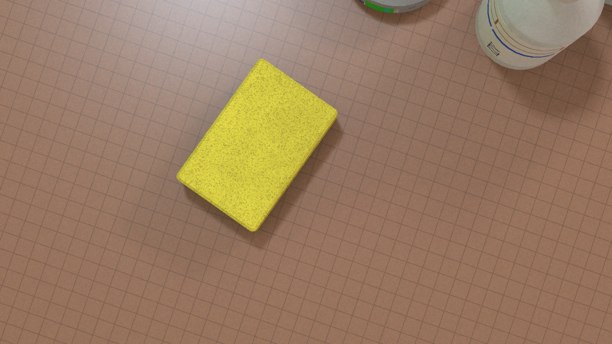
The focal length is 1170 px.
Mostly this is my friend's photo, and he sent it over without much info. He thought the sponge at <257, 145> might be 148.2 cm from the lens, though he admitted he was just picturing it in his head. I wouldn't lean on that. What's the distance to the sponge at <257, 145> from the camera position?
83.1 cm.
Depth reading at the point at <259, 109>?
83.3 cm.
